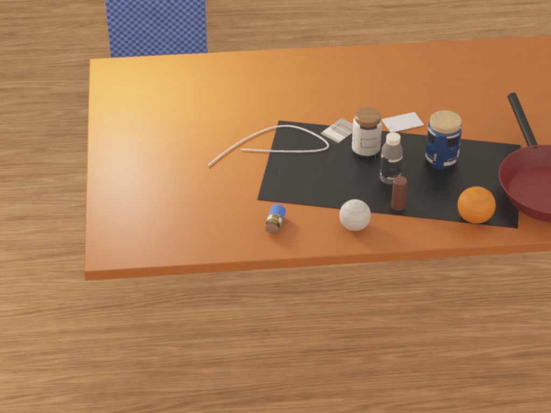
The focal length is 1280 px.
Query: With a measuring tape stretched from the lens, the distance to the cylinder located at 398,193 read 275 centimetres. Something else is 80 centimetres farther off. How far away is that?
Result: 355 centimetres
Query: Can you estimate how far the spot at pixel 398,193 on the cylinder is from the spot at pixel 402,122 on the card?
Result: ~32 centimetres
